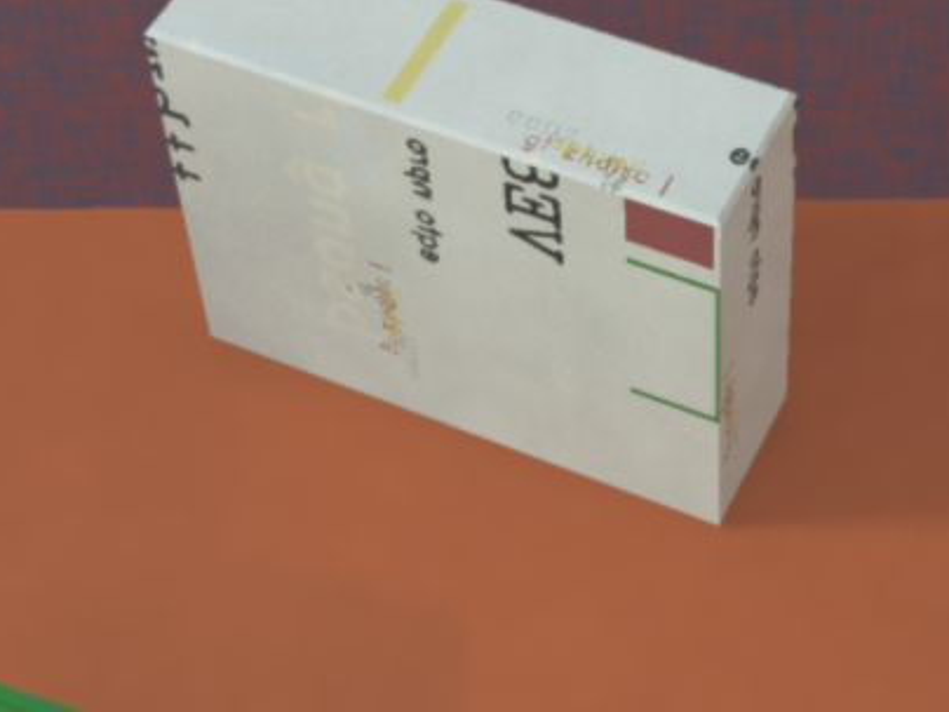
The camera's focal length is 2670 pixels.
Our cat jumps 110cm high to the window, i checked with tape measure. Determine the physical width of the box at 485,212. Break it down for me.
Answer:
Distance ~ 38.0 cm
Endpoints: (163, 111), (787, 319)
Size in the image = sqrt((787 - 163)**2 + (319 - 111)**2) = 658 px
Actual size = distance * size in the image / focal length = 38.0 * 658 / 2670 = 9.4 cm
